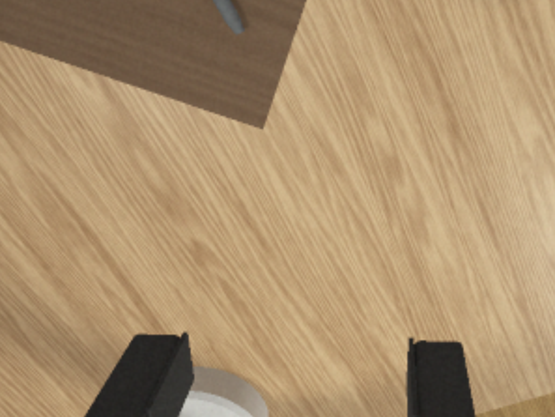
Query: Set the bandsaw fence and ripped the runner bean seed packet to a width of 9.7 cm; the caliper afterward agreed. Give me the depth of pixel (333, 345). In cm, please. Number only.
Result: 34.2
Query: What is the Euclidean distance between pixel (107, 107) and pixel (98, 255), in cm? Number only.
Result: 9.4
